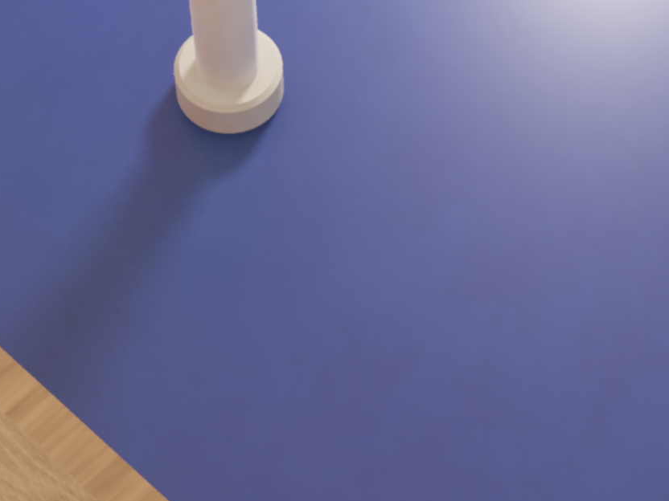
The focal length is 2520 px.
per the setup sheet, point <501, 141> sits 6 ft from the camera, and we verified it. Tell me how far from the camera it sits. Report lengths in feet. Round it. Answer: 6 ft
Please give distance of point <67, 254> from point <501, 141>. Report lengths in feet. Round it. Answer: 1 ft
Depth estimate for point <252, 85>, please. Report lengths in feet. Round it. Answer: 6 ft
